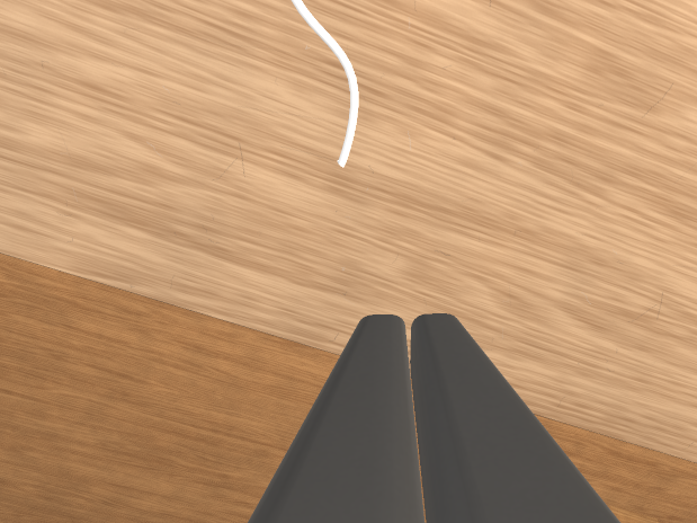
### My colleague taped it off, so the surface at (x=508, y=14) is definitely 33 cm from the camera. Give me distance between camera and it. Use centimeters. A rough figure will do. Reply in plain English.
That's given as 33 cm.

